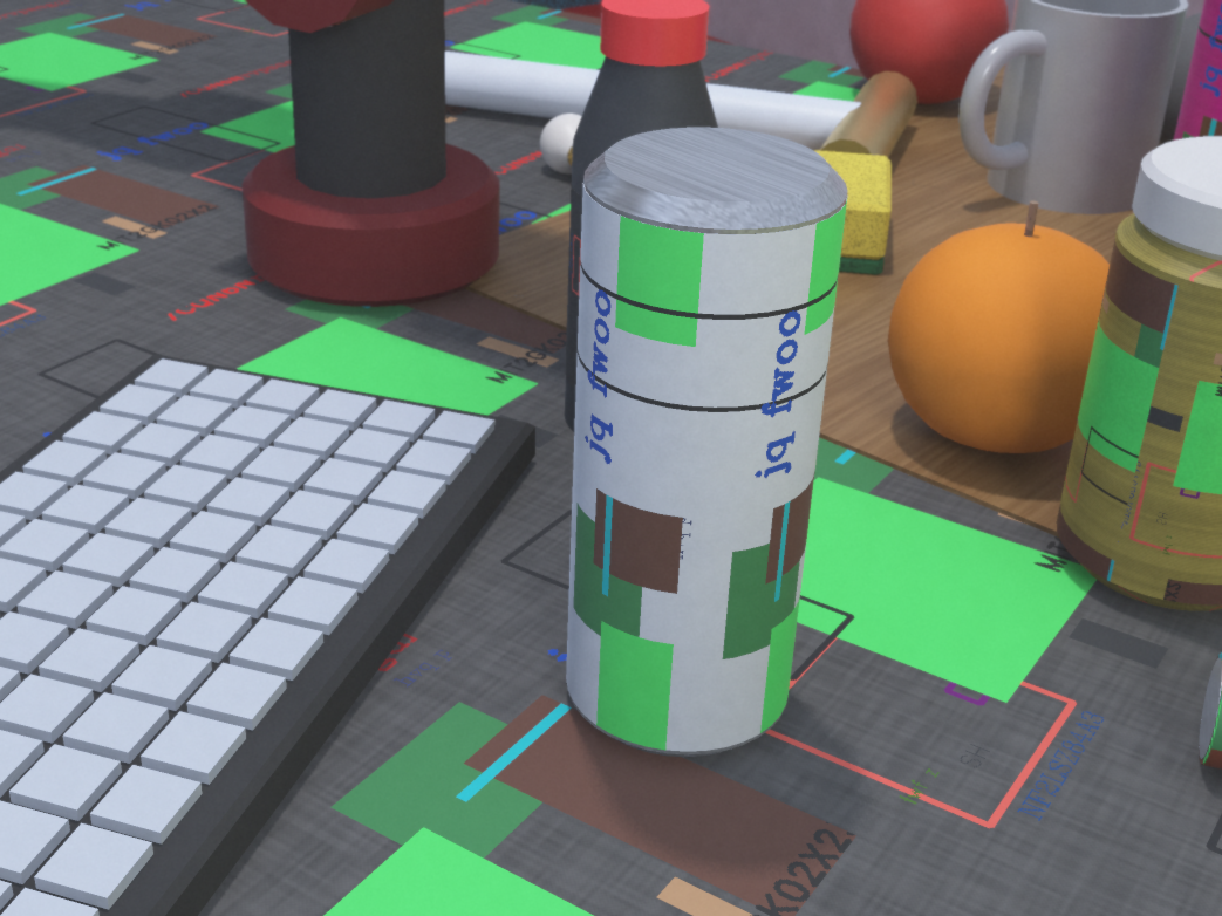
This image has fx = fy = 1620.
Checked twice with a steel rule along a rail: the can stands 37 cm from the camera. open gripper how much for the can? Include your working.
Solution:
Depth ~ 37.0 cm (as stated)
Endpoints: (574, 429), (816, 454)
Size in pixels = sqrt((816 - 574)**2 + (454 - 429)**2) = 243 px
True size = depth * size in pixels / focal length = 37.0 * 243 / 1620 = 5.5 cm
